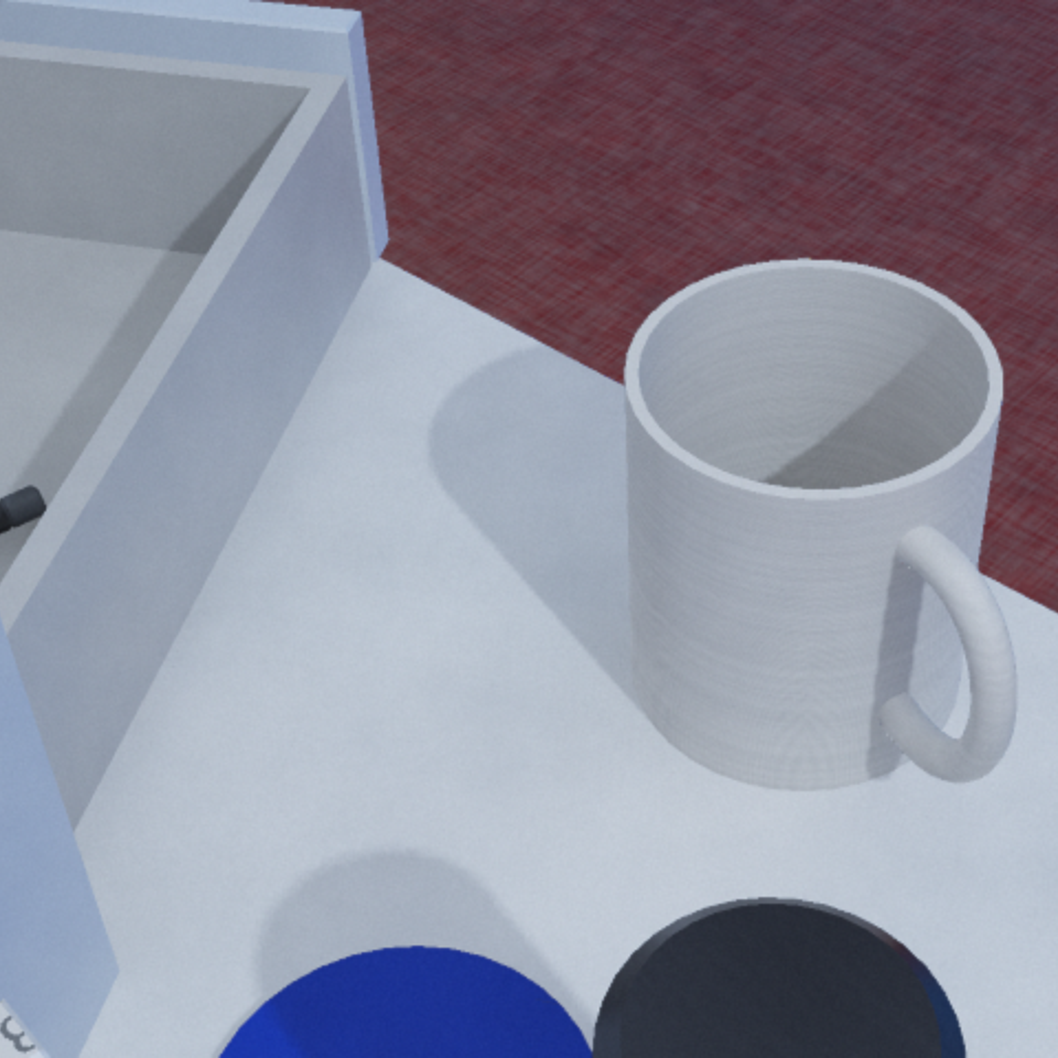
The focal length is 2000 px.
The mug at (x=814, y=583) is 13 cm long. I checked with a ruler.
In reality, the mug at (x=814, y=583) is 8.3 cm wide.
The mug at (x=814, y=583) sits 44.8 cm from the camera.
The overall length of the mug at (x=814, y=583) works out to 13 cm.
